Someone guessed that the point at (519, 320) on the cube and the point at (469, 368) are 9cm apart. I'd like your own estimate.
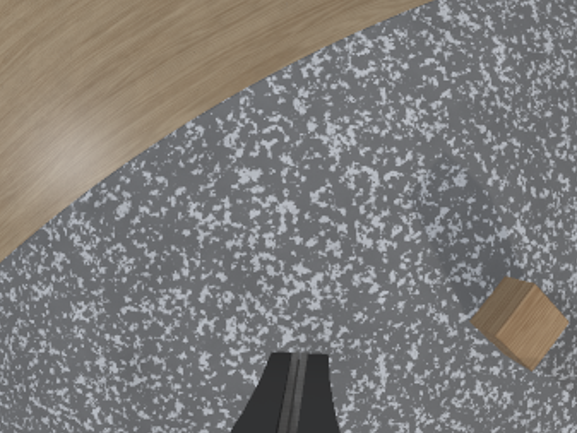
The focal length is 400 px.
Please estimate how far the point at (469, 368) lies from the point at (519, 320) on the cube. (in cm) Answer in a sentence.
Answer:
The segment joining the point at (519, 320) on the cube and the point at (469, 368) has a length of 6.1cm.
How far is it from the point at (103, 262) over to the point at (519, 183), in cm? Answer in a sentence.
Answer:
The distance from the point at (103, 262) to the point at (519, 183) is 29.4cm.
